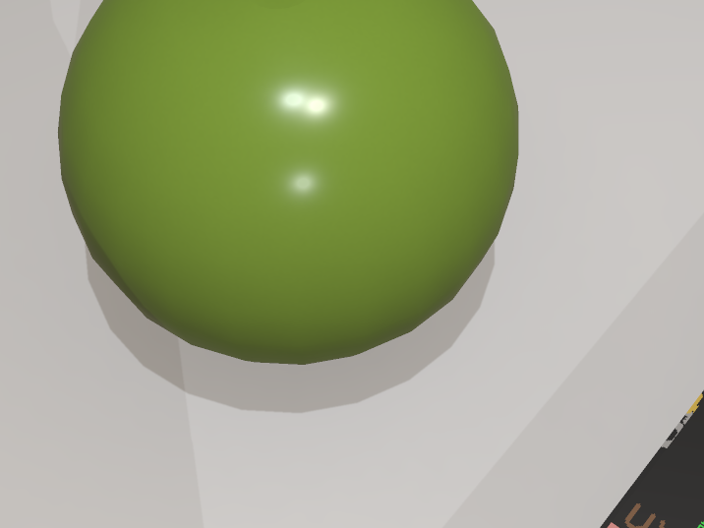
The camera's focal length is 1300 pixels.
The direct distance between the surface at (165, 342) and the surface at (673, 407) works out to 9.3 centimetres.
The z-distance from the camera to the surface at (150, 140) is 19.1 centimetres.
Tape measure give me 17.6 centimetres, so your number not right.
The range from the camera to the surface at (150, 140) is 17.6 centimetres.
